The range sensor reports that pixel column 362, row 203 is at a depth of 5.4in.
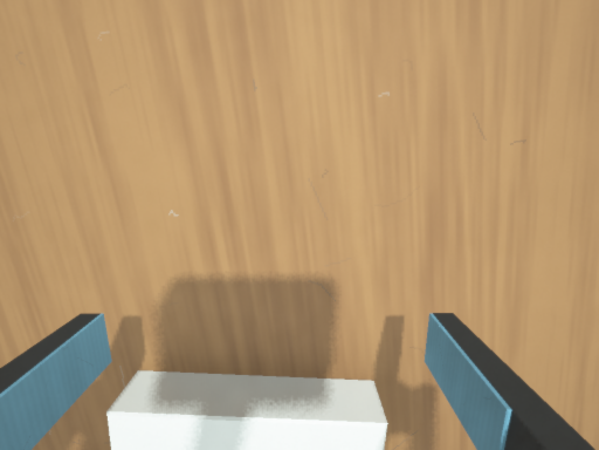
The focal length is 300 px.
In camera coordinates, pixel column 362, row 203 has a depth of 5.4in.
